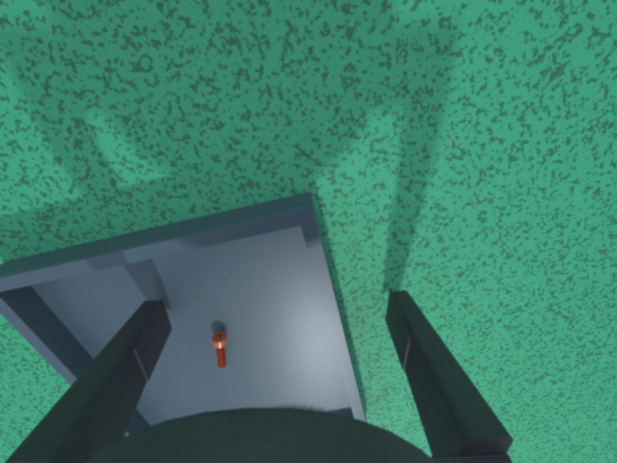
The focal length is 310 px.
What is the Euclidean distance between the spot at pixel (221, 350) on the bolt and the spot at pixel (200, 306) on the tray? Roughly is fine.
approximately 2 centimetres

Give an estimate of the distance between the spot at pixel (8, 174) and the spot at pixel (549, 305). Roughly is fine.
approximately 22 centimetres

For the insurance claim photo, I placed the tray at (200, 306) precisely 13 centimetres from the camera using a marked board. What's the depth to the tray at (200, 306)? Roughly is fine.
13 centimetres

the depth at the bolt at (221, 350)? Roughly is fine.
approximately 14 centimetres

